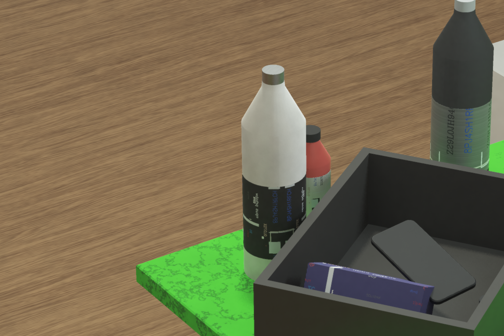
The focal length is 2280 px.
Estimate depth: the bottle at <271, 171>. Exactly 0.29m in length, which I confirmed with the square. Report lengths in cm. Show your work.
Physical size = 29.0 cm (from the question)
Endpoints: (272, 64), (275, 254)
Size in pixels = sqrt((275 - 272)^2 + (254 - 64)^2) = 190 px
Depth = focal length * physical size / size in pixels = 2280 * 29.0 / 190 = 348.0 cm
